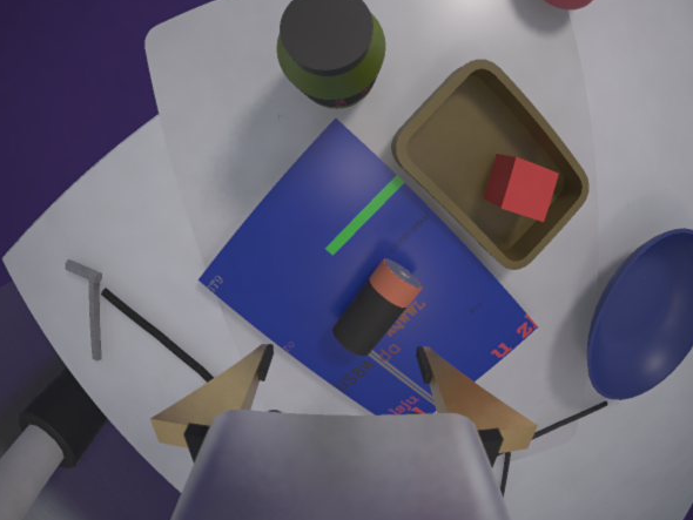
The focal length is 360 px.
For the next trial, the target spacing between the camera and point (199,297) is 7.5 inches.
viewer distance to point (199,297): 8.9 inches
